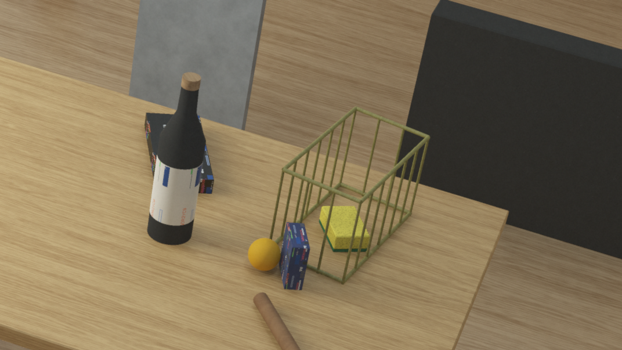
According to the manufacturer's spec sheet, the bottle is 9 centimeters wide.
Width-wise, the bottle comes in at 9 centimeters.
